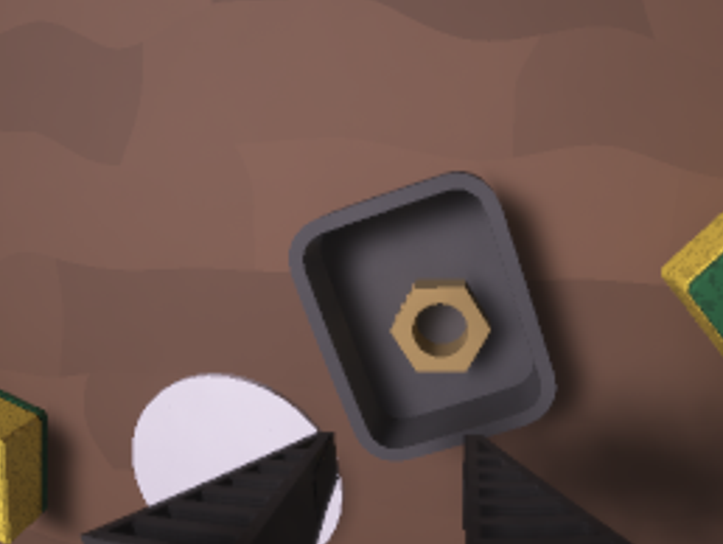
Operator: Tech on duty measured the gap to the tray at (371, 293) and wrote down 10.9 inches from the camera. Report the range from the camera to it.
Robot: It's 10.9 inches, as stated.
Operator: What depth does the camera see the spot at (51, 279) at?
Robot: 12.1 inches from the camera.
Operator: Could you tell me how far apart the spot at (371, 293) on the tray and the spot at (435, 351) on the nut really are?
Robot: I get 1.5 inches.
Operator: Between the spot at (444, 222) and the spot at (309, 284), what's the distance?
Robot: 2.5 inches
